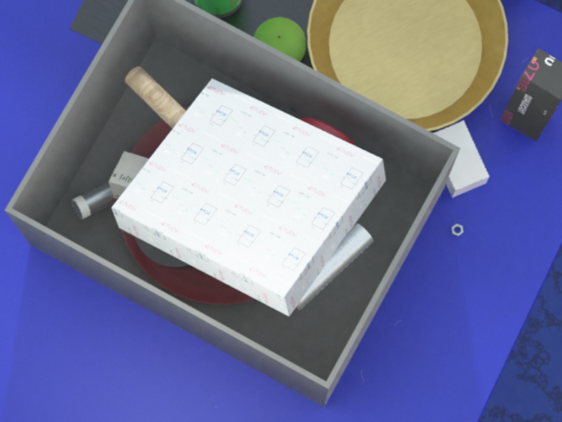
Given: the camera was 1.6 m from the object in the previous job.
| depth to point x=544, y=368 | 3.04 m. |
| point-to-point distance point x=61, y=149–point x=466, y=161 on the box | 0.48 m. |
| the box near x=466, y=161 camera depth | 2.32 m. |
